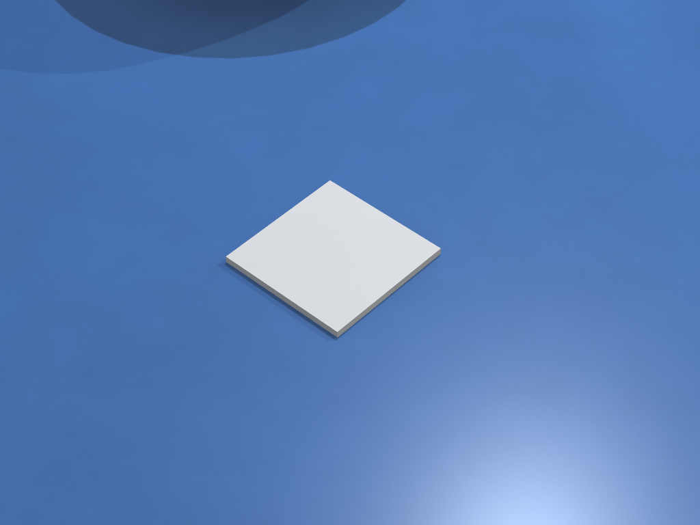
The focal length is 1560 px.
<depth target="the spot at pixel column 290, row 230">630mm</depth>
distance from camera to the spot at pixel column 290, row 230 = 630mm.
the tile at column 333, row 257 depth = 619mm.
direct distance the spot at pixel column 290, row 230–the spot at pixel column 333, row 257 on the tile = 24mm.
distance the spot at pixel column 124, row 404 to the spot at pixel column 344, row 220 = 123mm.
